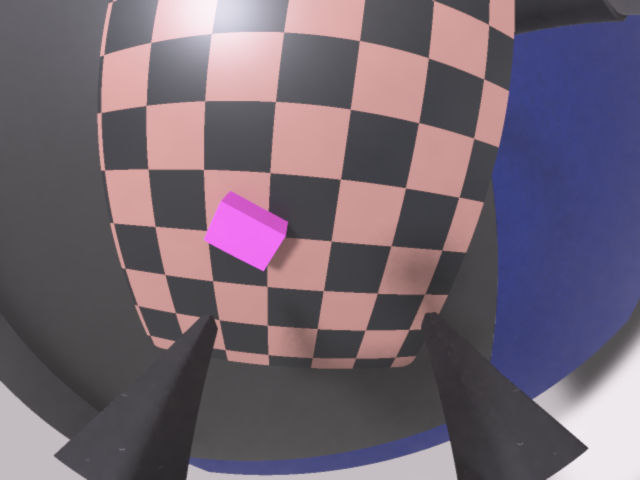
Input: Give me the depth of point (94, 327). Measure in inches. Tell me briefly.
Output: The z-distance from the camera to point (94, 327) is 8 inches.
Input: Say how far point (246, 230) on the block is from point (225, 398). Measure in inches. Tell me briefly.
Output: Taking depth into account, point (246, 230) on the block and point (225, 398) are 9.6 inches apart.
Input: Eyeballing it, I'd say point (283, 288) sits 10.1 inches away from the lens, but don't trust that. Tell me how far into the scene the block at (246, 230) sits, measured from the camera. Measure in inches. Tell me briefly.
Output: The distance from the camera to the block at (246, 230) is 5.3 inches.
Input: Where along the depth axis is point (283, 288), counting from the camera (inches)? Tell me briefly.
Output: Relative to the camera, point (283, 288) sits at a depth of 7 inches.
